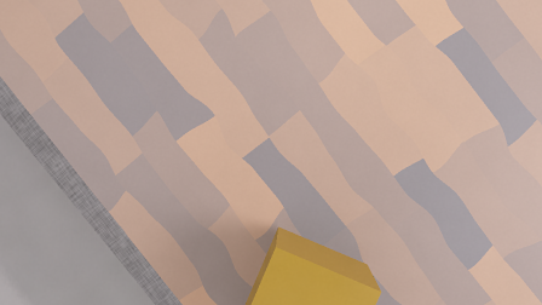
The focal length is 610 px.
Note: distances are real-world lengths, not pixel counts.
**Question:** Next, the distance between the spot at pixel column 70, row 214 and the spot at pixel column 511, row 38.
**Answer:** They're about 738 millimeters apart.

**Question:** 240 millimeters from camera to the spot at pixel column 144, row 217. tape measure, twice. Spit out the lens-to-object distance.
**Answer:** It's 240 millimeters away.

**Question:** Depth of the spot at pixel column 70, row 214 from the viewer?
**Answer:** The camera is 847 millimeters from the spot at pixel column 70, row 214.

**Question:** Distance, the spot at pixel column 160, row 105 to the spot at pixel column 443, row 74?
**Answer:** 110 millimeters

